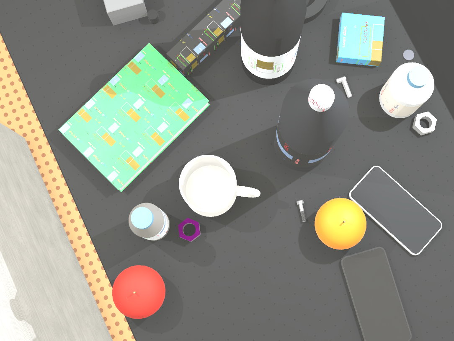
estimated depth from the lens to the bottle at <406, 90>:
105.4 cm
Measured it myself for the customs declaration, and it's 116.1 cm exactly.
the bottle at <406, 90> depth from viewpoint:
116.1 cm
